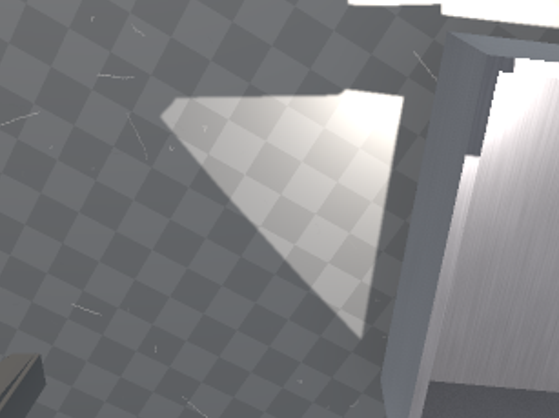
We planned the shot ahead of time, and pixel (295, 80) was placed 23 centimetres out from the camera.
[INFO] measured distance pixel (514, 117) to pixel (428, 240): 6 centimetres
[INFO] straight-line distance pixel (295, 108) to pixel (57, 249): 12 centimetres
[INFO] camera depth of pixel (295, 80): 23 centimetres
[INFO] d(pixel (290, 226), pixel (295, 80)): 6 centimetres
